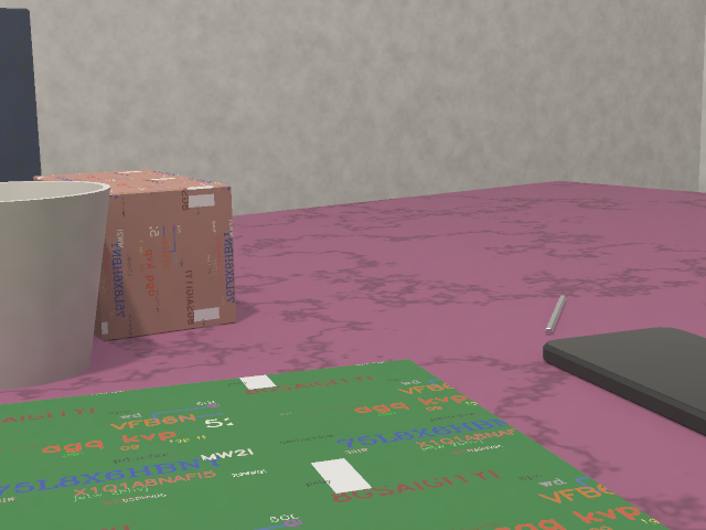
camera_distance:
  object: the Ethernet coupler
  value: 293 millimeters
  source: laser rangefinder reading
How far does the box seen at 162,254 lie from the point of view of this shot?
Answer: 505 millimeters.
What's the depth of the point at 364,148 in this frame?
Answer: 3598 millimeters.
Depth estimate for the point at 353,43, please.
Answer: 3516 millimeters.
